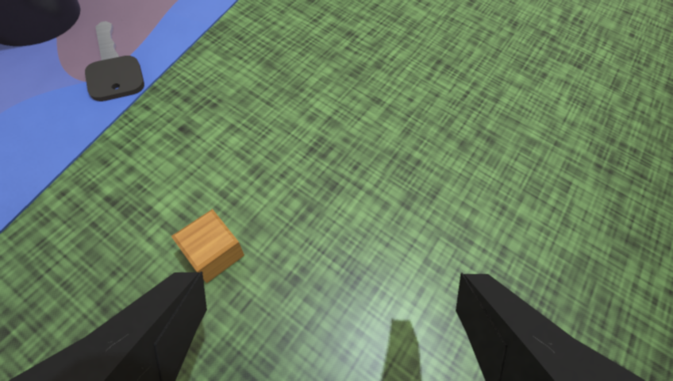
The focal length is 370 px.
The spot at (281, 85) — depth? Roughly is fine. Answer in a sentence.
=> The z-distance from the camera to the spot at (281, 85) is 0.2 meters.
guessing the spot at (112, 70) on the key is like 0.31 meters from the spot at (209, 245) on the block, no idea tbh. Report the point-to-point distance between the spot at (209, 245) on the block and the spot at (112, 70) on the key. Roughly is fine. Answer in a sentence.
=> A string stretched from the spot at (209, 245) on the block to the spot at (112, 70) on the key would measure 0.12 meters.
